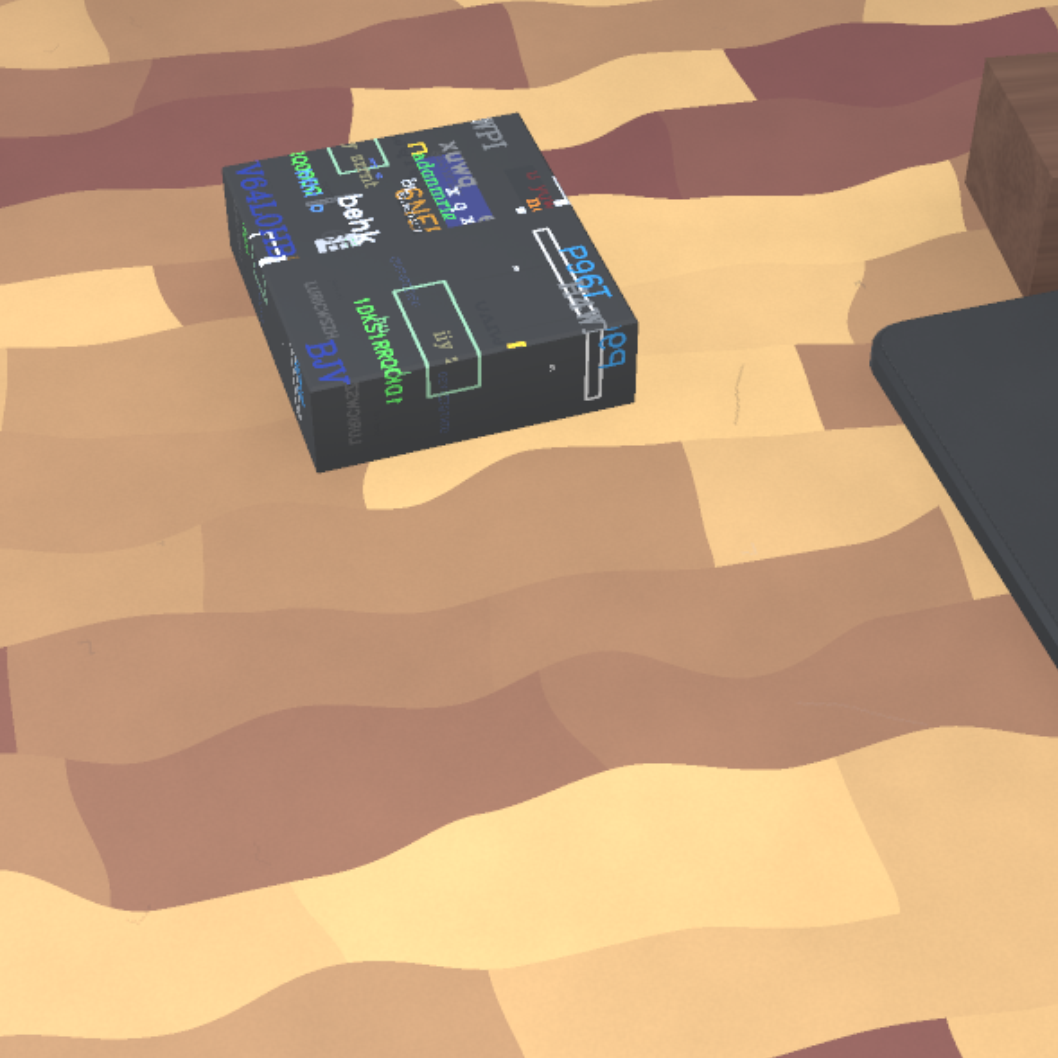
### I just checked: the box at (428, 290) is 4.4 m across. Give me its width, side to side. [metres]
That 4.4 m doesn't fit this picture. I'd estimate 0.08 m.

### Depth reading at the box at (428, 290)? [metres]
0.49 m

